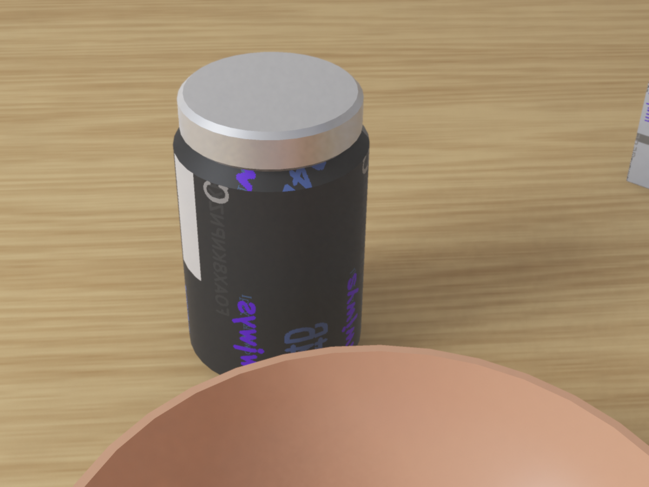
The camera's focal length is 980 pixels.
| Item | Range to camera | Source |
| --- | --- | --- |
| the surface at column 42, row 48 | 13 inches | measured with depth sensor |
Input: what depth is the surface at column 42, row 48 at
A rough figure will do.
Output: 13 inches
